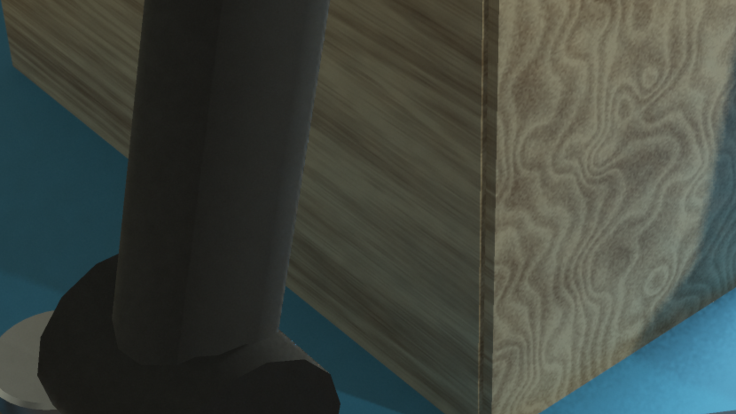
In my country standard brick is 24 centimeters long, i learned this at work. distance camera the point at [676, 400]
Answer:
approximately 94.5 centimeters
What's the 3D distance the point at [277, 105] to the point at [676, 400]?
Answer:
approximately 42.1 centimeters
